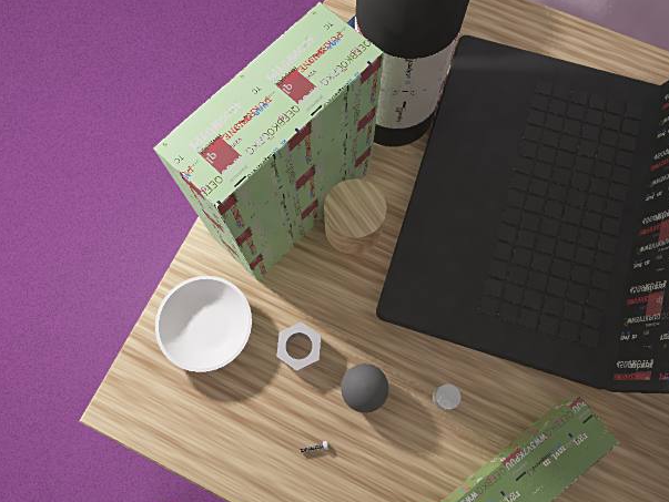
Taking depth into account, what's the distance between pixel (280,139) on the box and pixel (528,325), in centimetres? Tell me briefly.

Estimated: 30.3 centimeters.

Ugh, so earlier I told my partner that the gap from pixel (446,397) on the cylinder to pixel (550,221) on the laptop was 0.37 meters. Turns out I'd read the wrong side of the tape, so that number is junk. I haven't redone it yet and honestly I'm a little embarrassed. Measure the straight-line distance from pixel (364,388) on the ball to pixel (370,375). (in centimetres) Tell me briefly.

Estimated: 1.3 centimeters.

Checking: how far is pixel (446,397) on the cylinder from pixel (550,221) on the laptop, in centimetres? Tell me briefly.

About 20.3 centimeters apart.

